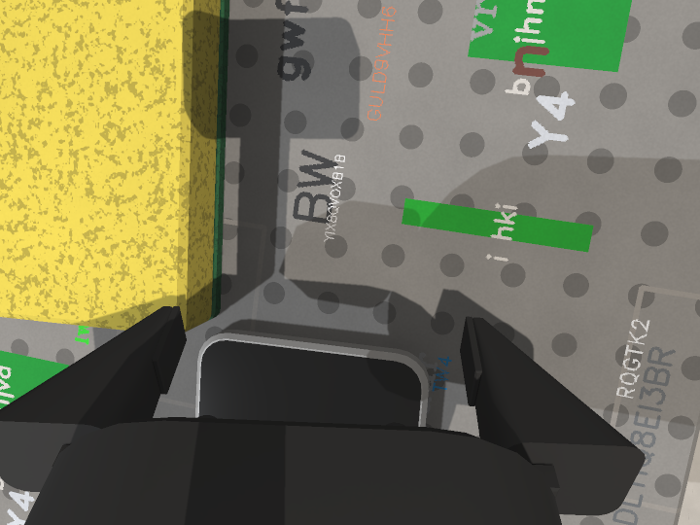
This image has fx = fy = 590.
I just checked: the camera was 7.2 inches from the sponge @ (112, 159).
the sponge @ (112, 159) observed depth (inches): 7.2
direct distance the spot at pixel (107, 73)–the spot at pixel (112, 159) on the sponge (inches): 1
